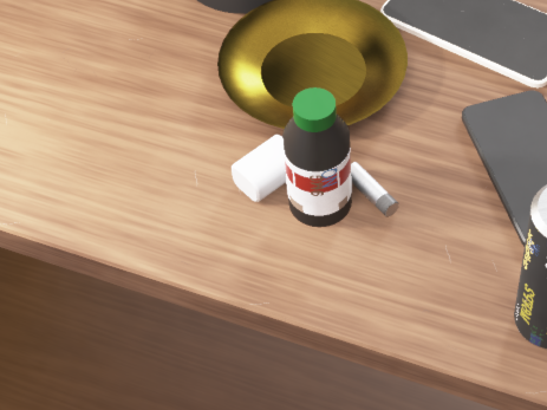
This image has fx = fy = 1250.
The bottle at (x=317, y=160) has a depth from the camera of 0.878 m.
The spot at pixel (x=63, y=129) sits 1.017 m from the camera.
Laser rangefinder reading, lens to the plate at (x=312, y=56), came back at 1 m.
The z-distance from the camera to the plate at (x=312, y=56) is 1 m.
